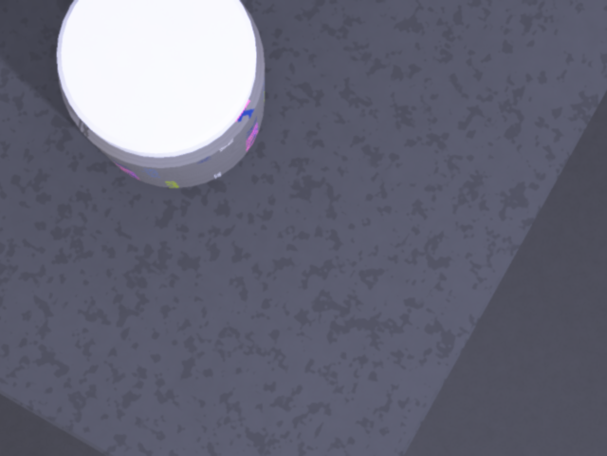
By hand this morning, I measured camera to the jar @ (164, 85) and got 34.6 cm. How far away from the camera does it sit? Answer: 34.6 cm.
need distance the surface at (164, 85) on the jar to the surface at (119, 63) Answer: 1.6 cm.
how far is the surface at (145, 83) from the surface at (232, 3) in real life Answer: 3.9 cm.
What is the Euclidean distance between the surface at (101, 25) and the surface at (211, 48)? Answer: 3.7 cm.
